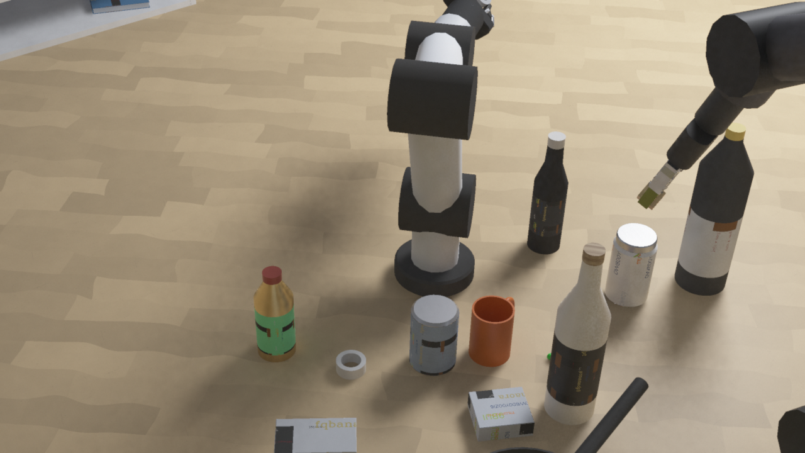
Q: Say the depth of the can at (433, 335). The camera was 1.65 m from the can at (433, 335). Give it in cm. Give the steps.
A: Depth ≈ 165.0 cm (from the question)
So the depth is 165.0 cm.
